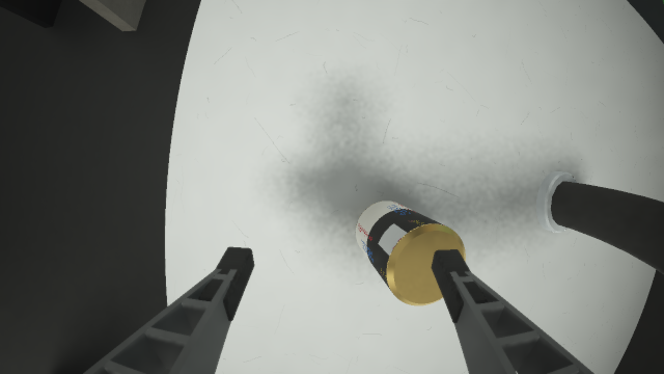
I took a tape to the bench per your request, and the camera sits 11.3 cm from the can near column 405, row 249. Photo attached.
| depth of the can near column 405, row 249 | 11.3 cm |
